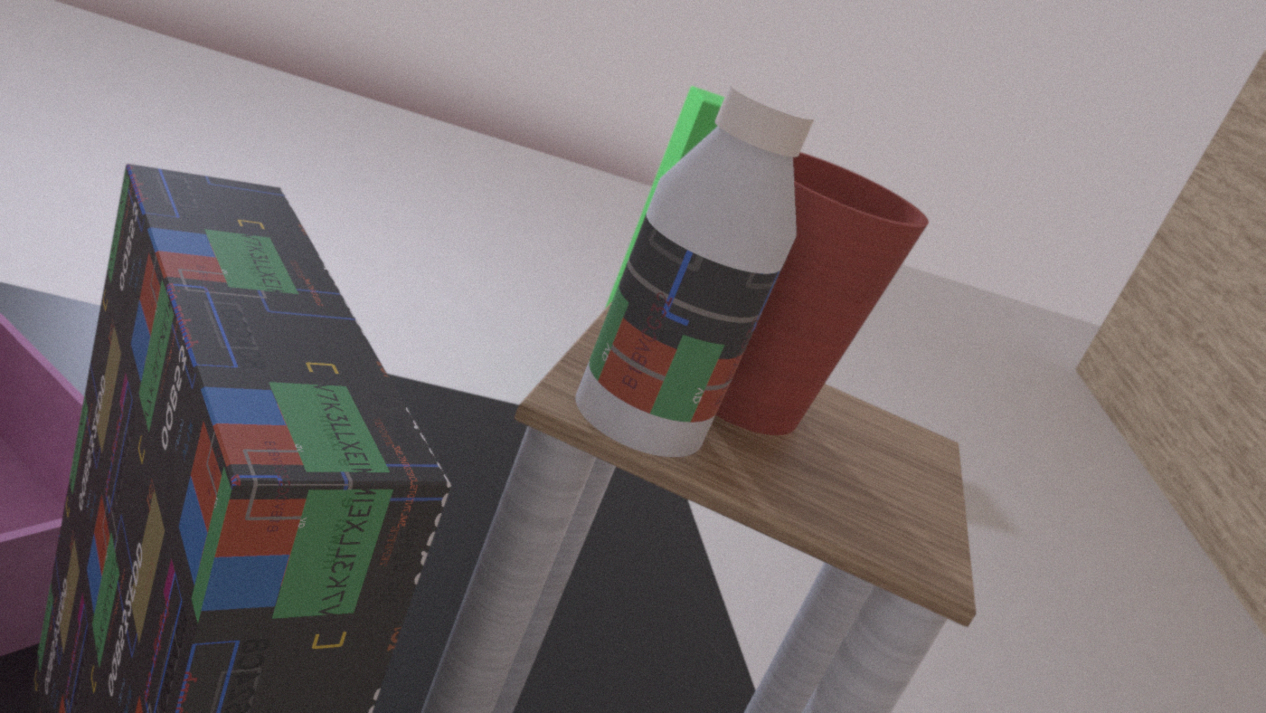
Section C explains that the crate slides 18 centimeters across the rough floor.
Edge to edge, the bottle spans 5 centimeters.
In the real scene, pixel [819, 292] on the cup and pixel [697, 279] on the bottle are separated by 6 centimeters, point to point.
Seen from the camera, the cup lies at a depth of 40 centimeters.
